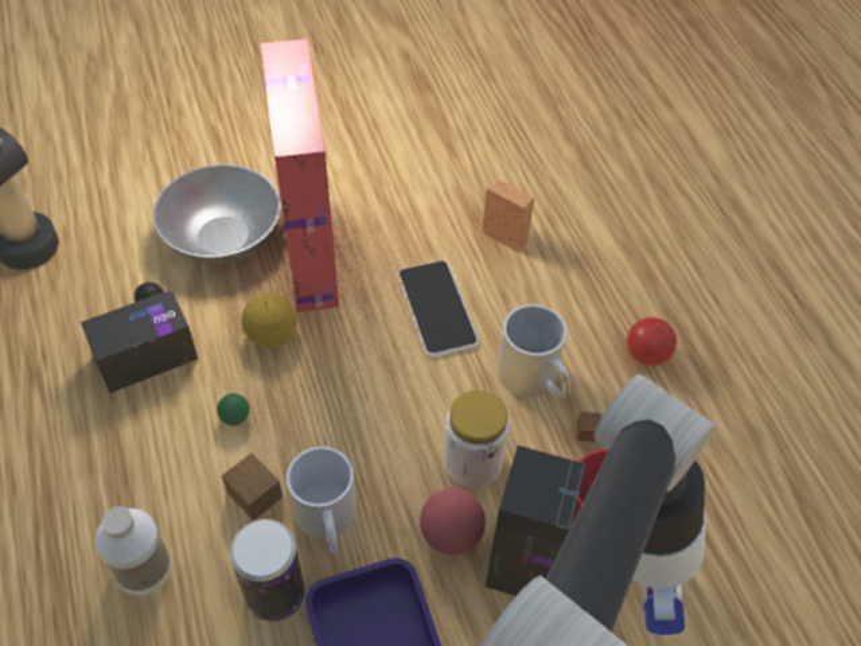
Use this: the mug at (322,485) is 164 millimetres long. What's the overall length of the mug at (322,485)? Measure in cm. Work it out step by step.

Actual span ≈ 16.4 cm (as stated)
Answer: 16.4 cm
